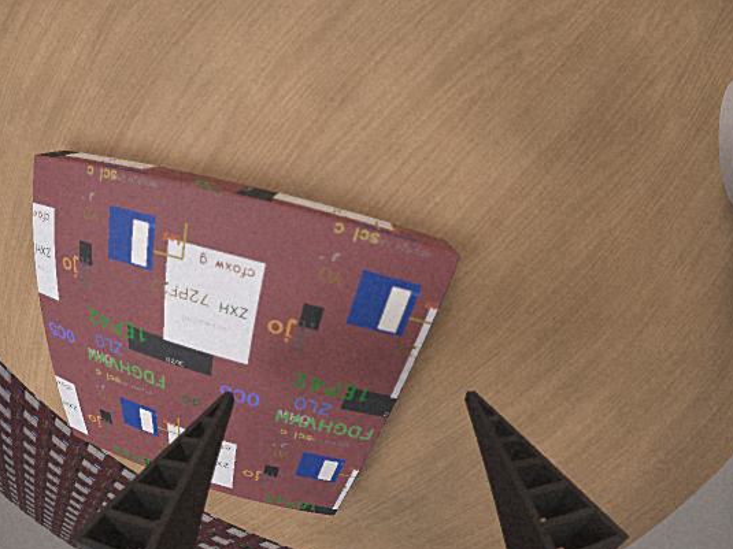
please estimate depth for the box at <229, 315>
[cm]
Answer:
12.1cm
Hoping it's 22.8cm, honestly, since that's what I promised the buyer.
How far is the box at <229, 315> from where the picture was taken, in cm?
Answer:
12.1cm
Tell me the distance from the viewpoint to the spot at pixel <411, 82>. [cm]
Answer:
11.4cm
